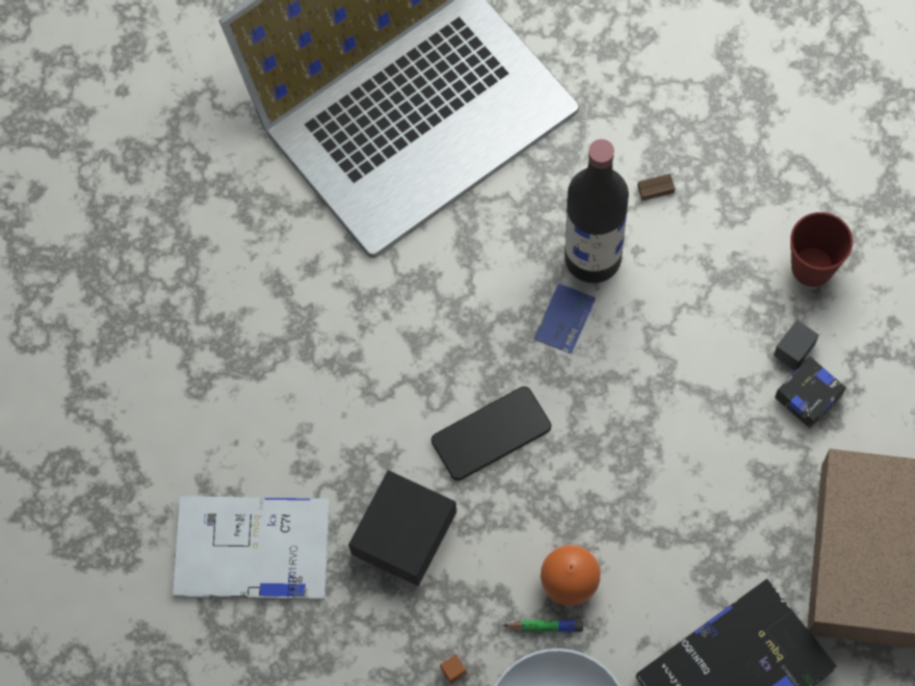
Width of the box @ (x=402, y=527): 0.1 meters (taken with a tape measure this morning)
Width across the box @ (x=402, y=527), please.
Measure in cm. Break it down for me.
True size ~ 10.0 cm (as stated)
There's nothing to calculate: the width is 10.0 cm.
